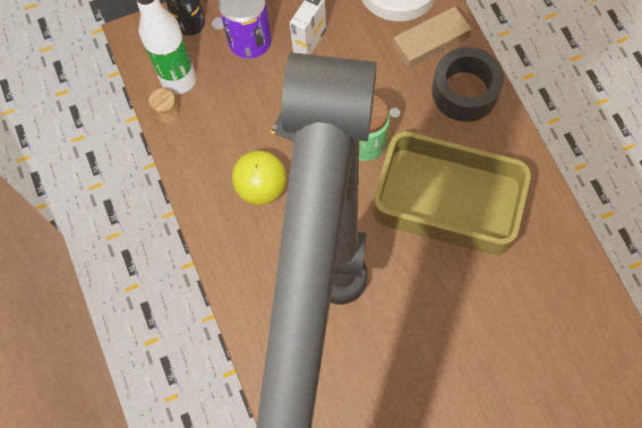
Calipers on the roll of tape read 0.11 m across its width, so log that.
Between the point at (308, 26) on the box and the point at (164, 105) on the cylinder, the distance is 0.27 m.
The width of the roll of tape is 0.11 m.
